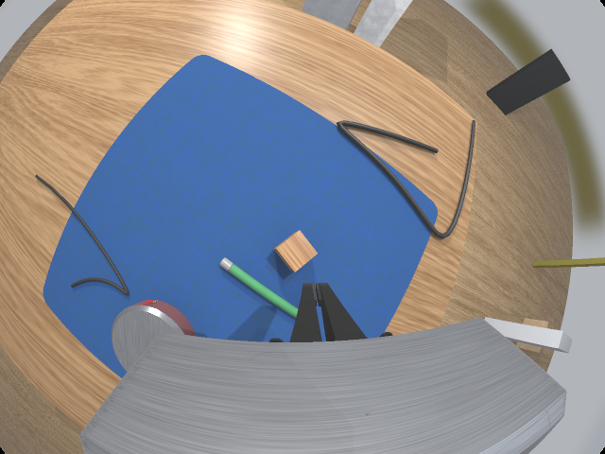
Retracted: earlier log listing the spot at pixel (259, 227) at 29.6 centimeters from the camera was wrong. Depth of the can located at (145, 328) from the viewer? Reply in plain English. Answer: Roughly 15.5 centimeters from the viewpoint.
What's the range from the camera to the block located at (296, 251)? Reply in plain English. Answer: Close to 19.9 centimeters.
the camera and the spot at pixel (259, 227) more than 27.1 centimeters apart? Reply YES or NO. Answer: NO
